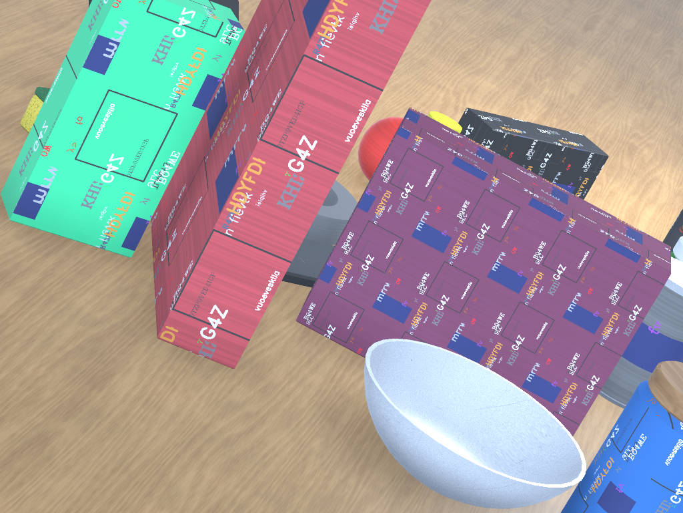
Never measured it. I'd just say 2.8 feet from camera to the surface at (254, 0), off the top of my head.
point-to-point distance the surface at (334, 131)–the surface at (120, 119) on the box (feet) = 0.6
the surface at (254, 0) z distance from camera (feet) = 7.3
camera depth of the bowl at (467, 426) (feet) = 4.8
